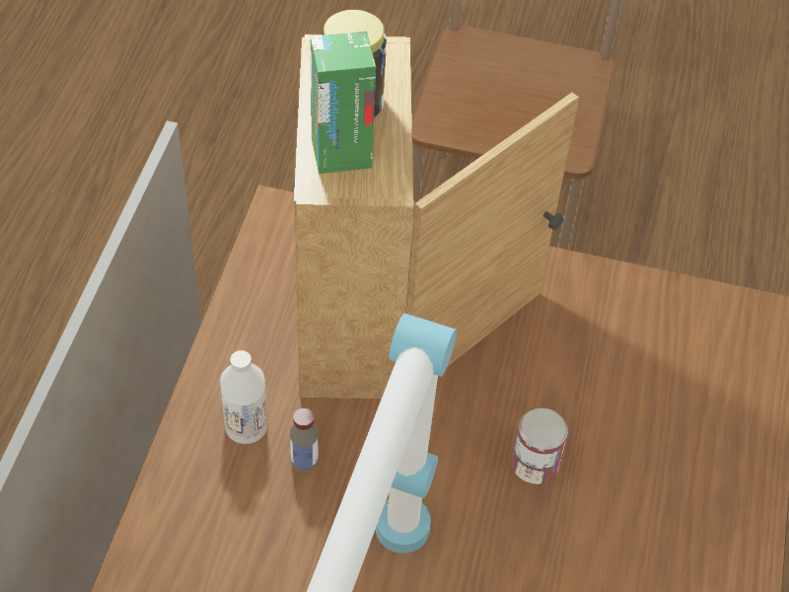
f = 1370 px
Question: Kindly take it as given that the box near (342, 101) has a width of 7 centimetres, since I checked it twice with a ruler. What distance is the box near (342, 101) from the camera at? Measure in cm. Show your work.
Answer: Real span: about 7.0 cm (as stated)
Edge pixels: (310, 102), (373, 102)
Span in pixels = 373 - 310 = 63 px
Distance from the camera = focal length * real span / span in pixels = 1370 * 7.0 / 63 = 152.2 cm
